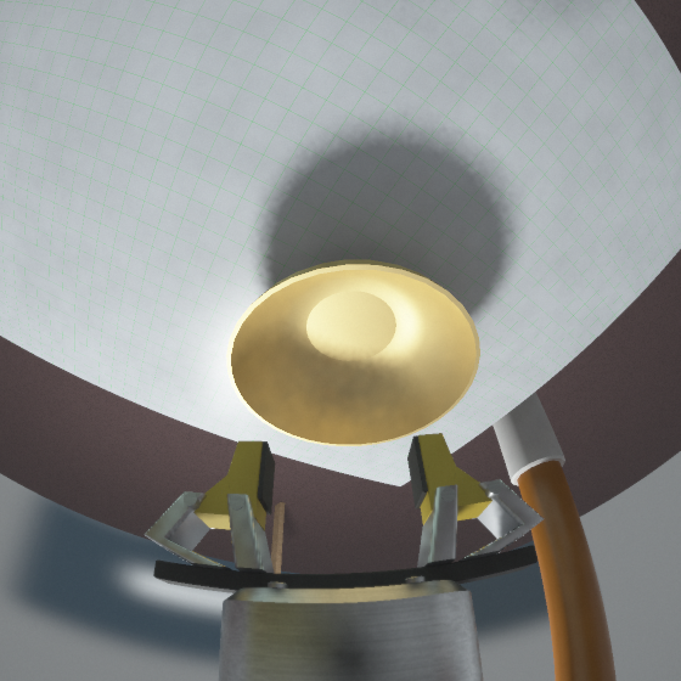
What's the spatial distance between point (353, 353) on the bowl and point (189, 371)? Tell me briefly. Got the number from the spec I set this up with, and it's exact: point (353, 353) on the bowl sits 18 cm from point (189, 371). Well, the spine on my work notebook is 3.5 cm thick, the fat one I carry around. As the crow flies, point (353, 353) on the bowl to point (189, 371) is 18 cm.
